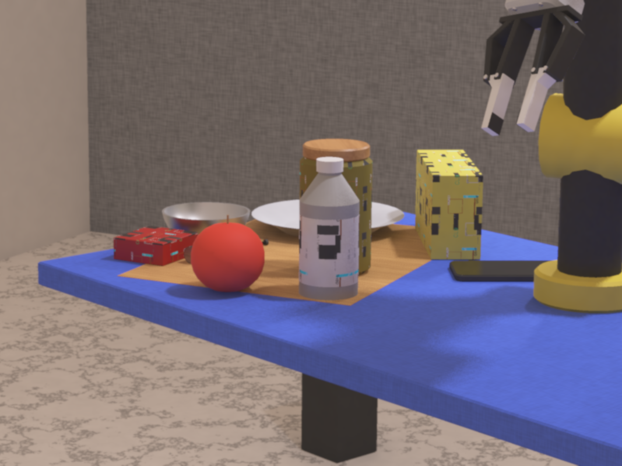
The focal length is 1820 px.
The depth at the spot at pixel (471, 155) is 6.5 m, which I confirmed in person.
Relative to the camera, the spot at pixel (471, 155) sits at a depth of 6.5 m.
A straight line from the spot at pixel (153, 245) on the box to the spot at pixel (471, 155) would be 4.2 m long.
